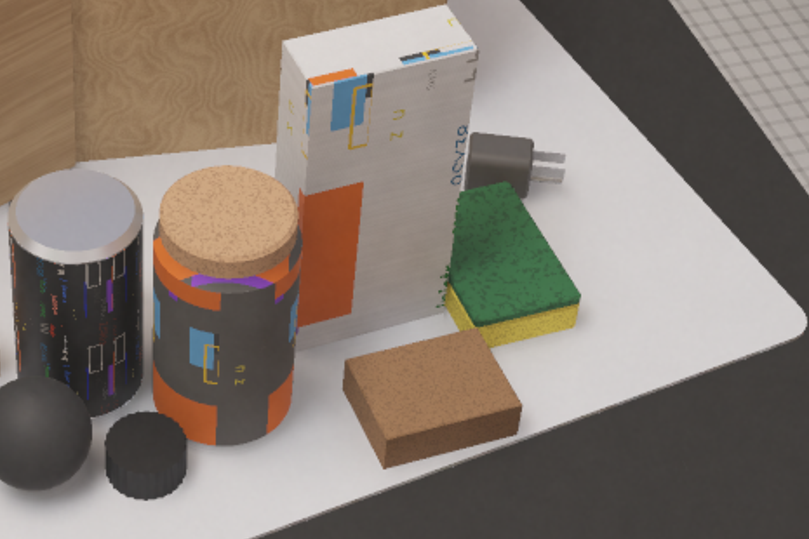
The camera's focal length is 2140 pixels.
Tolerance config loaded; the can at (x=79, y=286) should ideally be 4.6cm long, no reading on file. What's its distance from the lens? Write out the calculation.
Physical size ≈ 11.3 cm
Opposite edges: (74, 169), (74, 390)
Size in pixels = 390 - 169 = 221 px
Depth = focal length * physical size / size in pixels = 2140 * 11.3 / 221 = 109.4 cm
